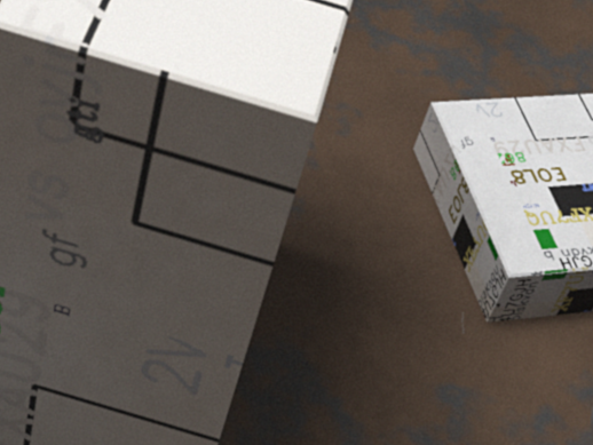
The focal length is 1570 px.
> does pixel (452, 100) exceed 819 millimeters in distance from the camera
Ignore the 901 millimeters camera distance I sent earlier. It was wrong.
no
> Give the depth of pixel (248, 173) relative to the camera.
~281 millimeters
